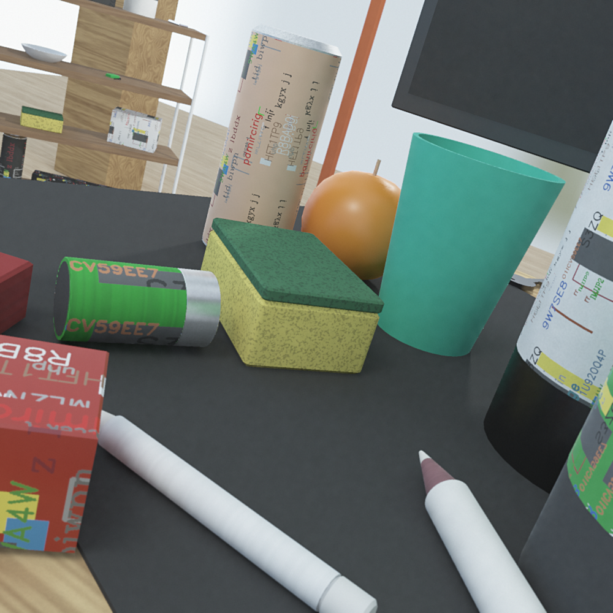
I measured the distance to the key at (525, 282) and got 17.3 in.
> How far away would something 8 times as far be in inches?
138.4 in
